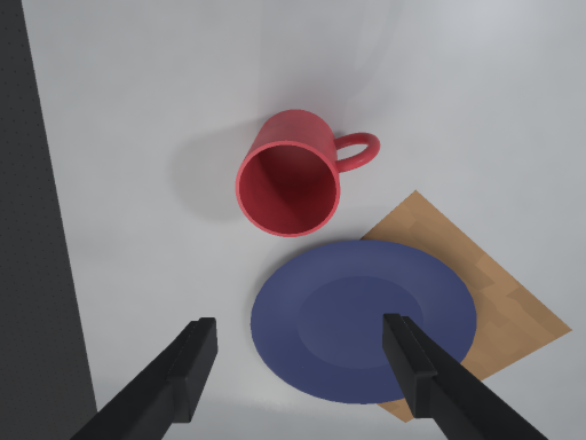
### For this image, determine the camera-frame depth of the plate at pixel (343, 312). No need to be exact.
46cm

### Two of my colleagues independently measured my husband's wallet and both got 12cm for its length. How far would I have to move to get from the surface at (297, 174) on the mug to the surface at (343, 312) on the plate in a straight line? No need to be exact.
19cm

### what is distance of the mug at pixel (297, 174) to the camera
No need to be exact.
37cm

